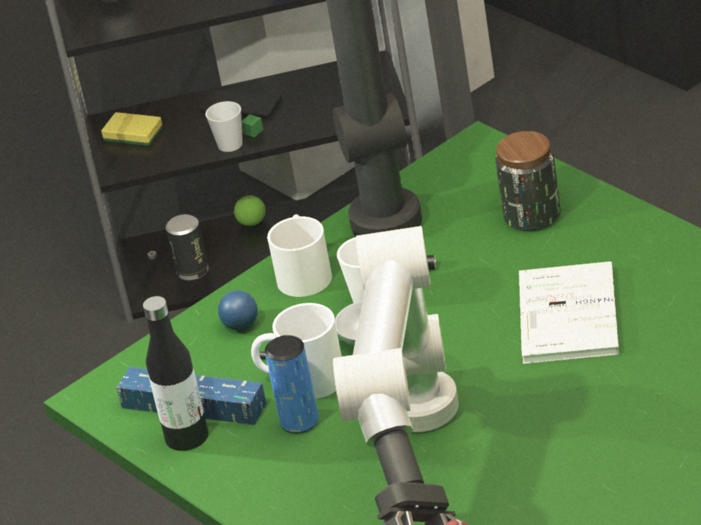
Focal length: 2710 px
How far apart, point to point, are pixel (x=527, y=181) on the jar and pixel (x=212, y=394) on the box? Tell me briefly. Close to 0.56 m.
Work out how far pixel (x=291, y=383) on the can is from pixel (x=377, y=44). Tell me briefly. approx 0.52 m
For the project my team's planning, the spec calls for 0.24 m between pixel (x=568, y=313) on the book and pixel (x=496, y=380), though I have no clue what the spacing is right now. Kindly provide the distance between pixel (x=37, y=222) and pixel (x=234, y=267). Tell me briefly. Close to 0.51 m.
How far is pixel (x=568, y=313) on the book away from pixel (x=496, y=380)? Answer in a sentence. They're about 0.15 m apart.
